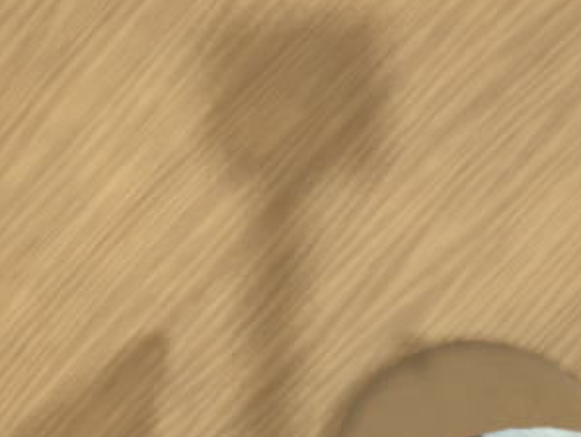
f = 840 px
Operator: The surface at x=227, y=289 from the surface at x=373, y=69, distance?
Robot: Somewhere around 80 mm.
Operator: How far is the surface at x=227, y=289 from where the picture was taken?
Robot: Its depth is about 259 mm.
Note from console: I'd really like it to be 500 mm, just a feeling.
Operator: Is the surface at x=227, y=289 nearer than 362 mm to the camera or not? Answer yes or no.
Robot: yes
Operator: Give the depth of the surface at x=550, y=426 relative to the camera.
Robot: The surface at x=550, y=426 sits about 164 mm away.
